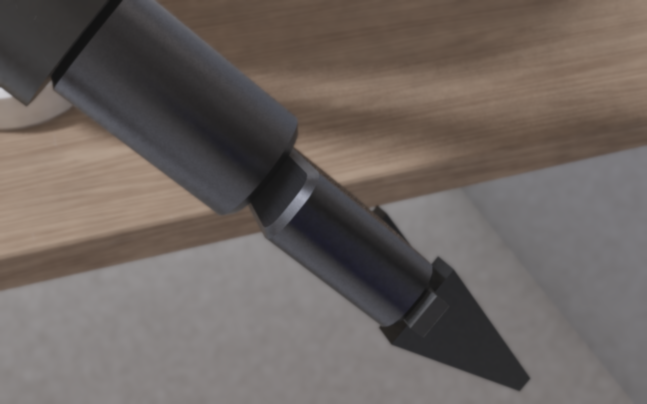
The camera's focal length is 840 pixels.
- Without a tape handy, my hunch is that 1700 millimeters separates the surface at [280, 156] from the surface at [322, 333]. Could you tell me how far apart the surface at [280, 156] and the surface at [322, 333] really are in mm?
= 1343
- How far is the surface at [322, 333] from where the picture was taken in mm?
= 1582
